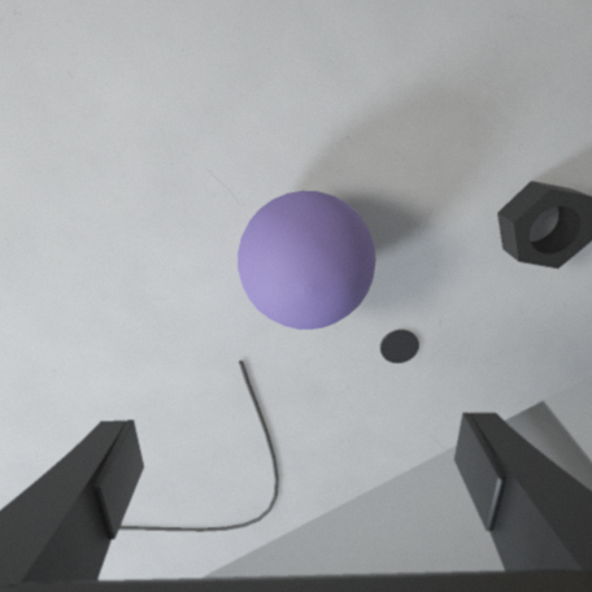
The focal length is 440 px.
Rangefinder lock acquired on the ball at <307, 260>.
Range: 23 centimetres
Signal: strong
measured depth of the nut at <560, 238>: 29.7 centimetres
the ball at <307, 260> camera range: 23 centimetres
